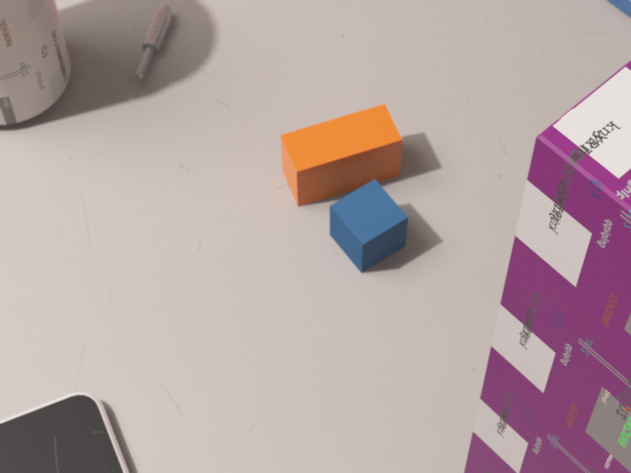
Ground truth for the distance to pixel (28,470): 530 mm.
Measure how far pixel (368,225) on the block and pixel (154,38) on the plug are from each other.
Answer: Around 149 mm
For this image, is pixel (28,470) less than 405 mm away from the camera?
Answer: No
